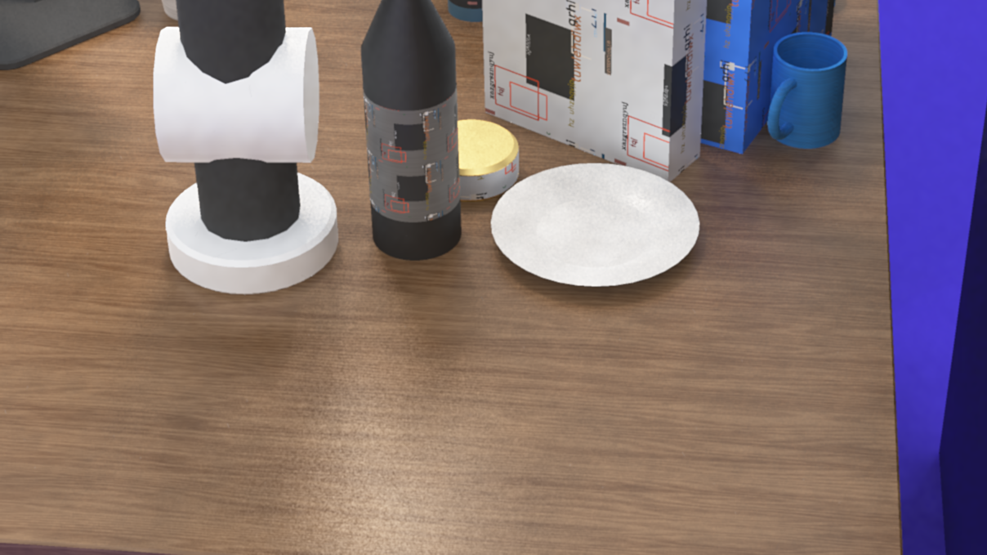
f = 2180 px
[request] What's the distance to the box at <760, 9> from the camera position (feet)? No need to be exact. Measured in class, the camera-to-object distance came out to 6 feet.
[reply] 6 feet
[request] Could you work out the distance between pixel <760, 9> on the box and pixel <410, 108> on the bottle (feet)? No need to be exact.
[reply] 1 foot
